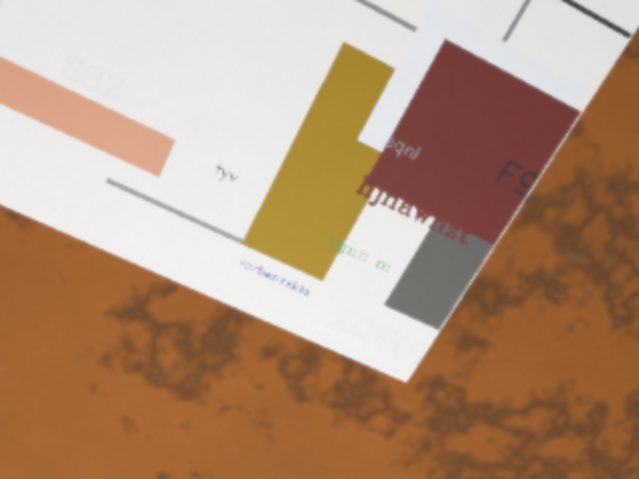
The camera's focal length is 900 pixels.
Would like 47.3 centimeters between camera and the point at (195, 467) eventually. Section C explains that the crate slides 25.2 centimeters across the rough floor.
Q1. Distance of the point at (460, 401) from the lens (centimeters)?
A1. 36.2

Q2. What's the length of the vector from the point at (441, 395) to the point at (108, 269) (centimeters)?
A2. 14.1

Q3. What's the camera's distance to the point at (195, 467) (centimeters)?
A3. 37.5

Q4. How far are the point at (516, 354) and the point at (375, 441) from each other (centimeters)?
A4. 6.9

